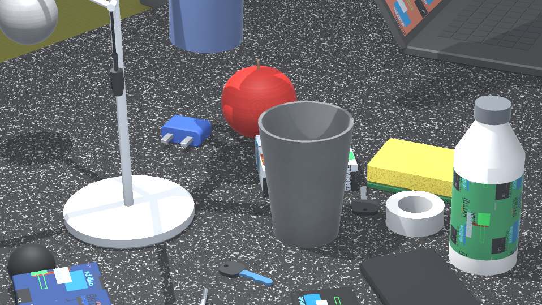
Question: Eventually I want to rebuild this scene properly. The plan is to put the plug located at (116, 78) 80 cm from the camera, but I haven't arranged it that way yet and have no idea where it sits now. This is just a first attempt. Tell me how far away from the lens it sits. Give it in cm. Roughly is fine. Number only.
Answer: 101

